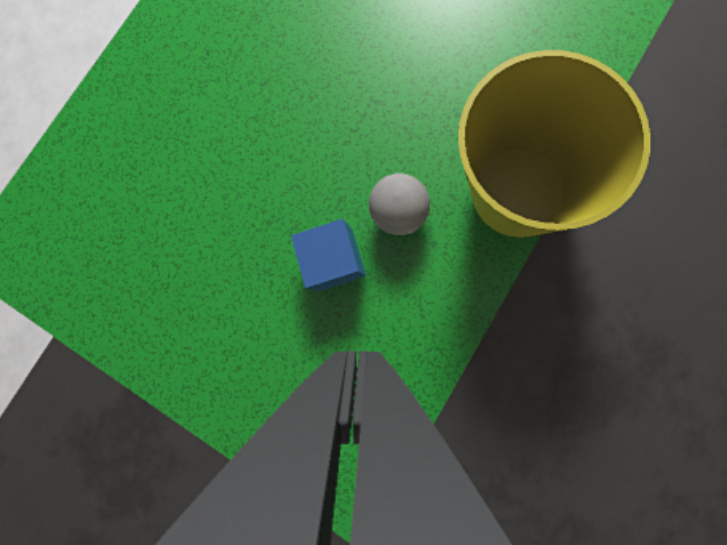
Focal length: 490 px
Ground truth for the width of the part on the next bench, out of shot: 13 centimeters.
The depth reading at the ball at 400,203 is 29.7 centimeters.
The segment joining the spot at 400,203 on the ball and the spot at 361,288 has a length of 6.9 centimeters.
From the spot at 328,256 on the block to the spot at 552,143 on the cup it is 16 centimeters.
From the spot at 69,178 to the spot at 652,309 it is 41.6 centimeters.
